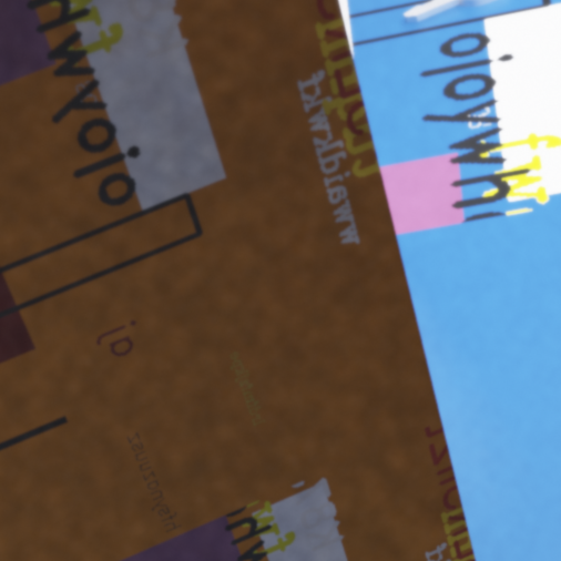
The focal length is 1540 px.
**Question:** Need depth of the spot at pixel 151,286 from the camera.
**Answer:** 136 mm

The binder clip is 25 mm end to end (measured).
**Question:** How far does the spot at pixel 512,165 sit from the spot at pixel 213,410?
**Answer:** 323 mm

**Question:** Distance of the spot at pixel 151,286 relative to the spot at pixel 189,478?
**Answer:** 22 mm

